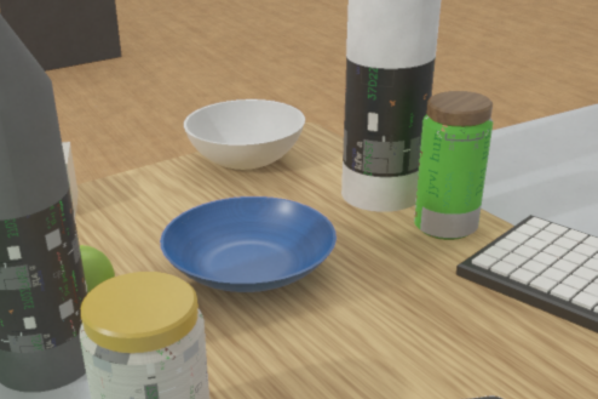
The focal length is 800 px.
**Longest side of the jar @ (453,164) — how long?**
Approx. 14.2 cm.

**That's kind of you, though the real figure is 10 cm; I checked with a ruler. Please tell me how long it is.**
10 cm.

